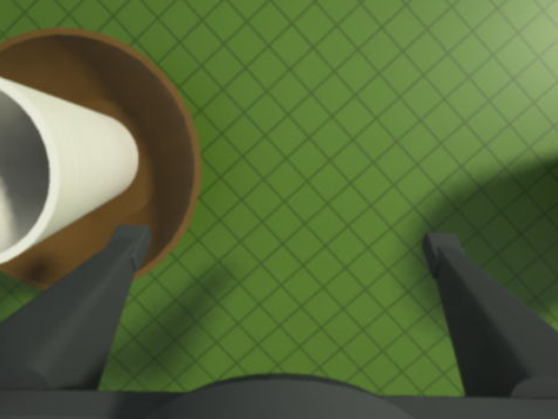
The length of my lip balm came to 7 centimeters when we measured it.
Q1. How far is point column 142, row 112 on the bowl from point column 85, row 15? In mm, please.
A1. 59 millimetres

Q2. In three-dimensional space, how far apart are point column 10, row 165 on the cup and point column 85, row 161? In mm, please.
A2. 64 millimetres

